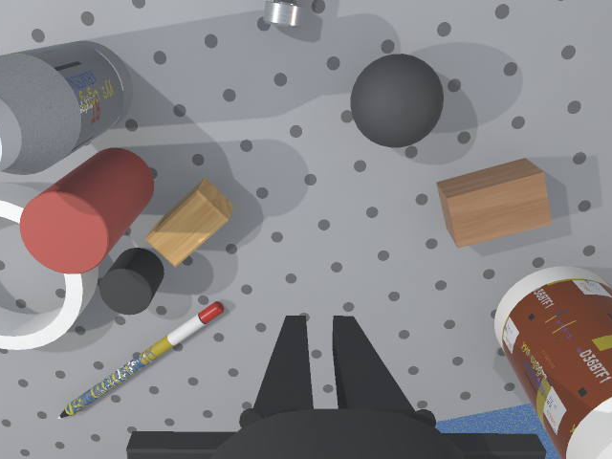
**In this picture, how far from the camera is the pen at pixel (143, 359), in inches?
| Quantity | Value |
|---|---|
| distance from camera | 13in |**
13in

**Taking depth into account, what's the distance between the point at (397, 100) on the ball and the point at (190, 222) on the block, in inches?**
about 4.6in

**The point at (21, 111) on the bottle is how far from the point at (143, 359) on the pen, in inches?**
about 7.4in

